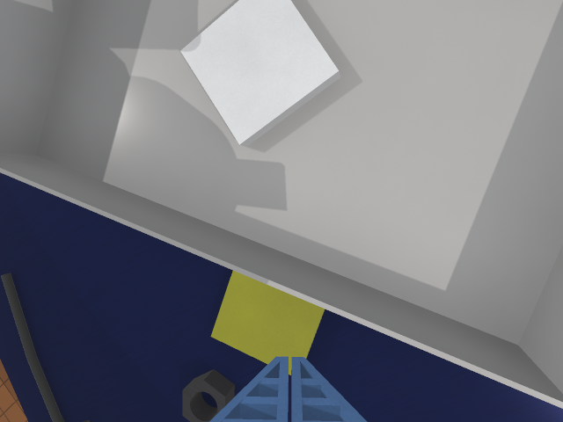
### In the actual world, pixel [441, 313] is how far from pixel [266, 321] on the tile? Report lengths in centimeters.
about 8.8 cm

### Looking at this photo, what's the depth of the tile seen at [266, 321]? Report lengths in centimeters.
about 19.6 cm

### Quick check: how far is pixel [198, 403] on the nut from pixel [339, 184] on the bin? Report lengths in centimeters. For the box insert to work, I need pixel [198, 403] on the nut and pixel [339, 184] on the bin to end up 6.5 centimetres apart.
about 14.9 cm

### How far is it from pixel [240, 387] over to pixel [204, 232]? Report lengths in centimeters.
about 9.5 cm

